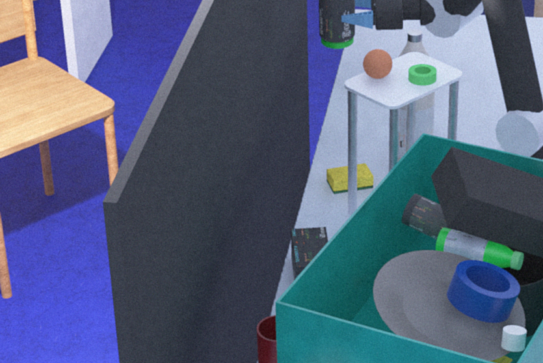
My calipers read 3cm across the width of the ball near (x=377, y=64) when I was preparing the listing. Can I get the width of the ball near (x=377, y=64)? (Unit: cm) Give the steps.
Real span = 3.0 cm (as stated)
So the width is 3.0 cm.
